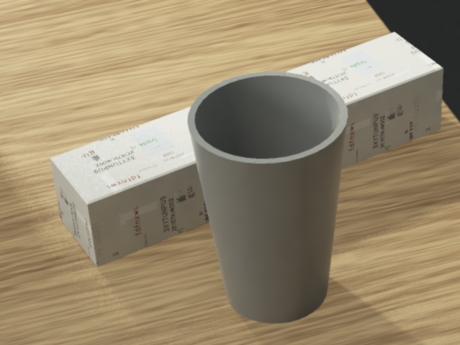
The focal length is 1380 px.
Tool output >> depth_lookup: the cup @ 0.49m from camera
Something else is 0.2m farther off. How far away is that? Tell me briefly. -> Going by the figure you gave, it's 0.69m.
